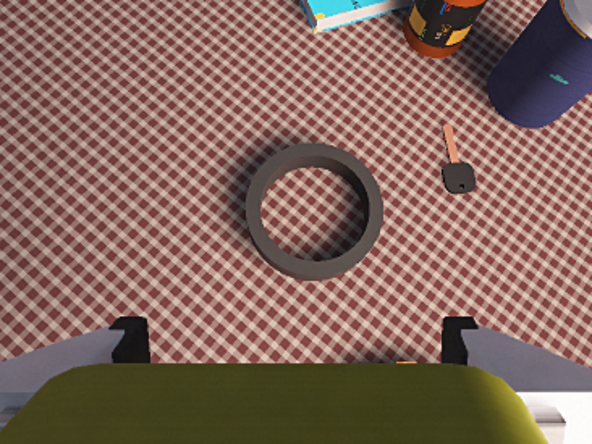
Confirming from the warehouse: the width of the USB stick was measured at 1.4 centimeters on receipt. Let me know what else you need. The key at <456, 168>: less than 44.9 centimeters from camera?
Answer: yes
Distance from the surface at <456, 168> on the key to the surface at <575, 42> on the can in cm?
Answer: 12.1 centimeters
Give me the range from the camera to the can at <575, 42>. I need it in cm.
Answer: 29.9 centimeters
